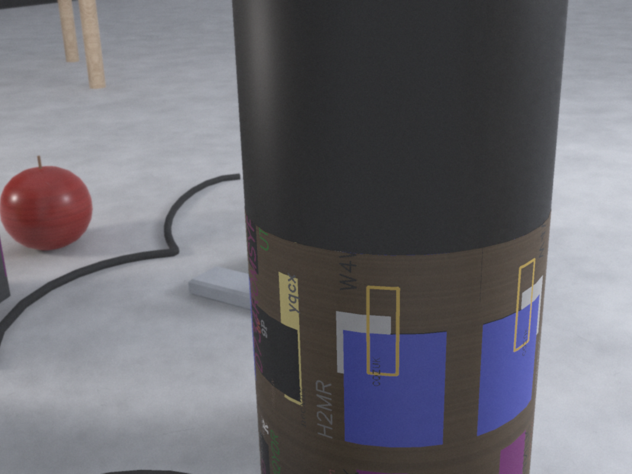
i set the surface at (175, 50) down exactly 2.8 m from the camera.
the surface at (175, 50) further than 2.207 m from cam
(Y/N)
Y.
